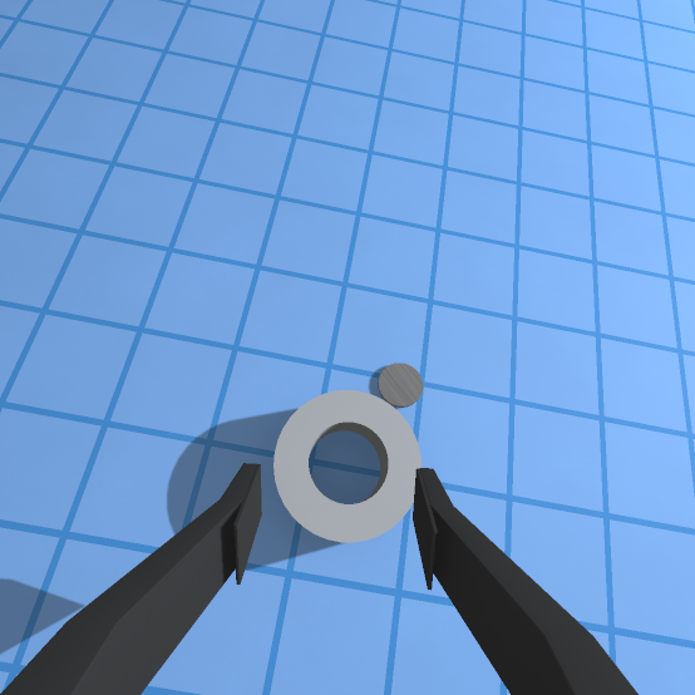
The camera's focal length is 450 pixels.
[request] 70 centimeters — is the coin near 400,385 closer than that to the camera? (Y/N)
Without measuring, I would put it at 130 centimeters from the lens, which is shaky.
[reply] Y
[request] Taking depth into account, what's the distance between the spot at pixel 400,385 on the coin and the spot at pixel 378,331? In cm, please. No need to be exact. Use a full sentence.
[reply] Going straight from the spot at pixel 400,385 on the coin to the spot at pixel 378,331 covers 3 centimeters.
